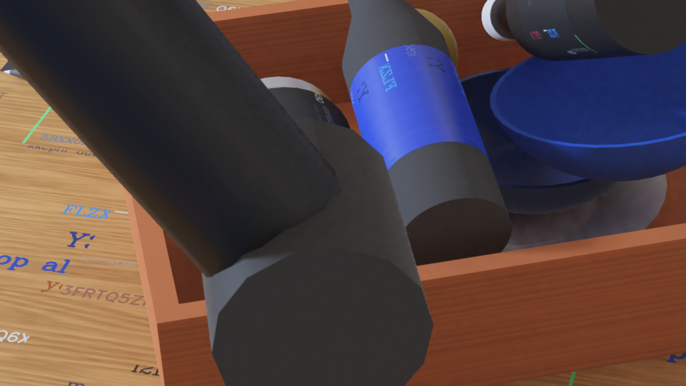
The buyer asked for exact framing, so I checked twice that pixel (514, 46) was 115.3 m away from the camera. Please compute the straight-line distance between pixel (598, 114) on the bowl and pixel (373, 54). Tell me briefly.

~15.5 cm

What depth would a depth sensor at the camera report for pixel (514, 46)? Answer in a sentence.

115.3 m can't be right. It looks like about 115.3 cm.

